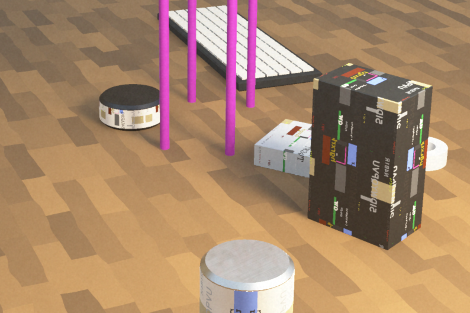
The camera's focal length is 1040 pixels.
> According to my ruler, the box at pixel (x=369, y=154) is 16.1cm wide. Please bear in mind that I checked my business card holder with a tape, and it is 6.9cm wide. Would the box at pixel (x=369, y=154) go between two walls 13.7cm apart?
No
